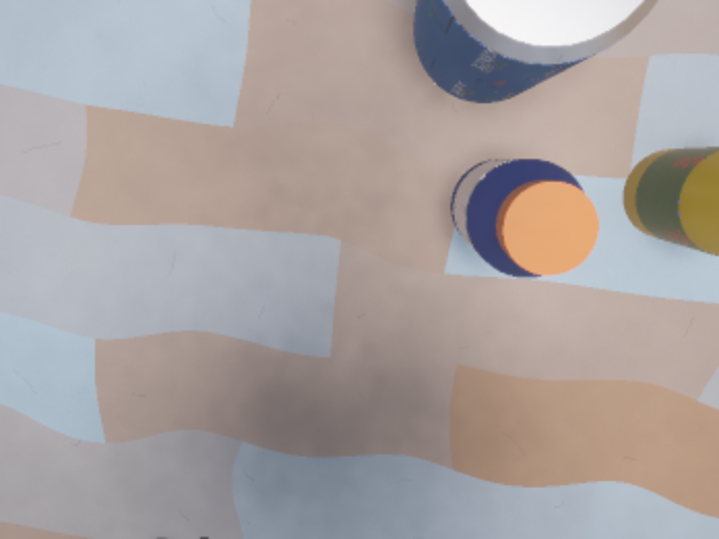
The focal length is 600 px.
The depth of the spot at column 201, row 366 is 30.9 centimetres.
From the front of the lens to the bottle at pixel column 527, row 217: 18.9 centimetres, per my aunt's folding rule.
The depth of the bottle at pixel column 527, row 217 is 18.9 centimetres.
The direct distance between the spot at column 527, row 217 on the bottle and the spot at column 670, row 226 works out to 9 centimetres.
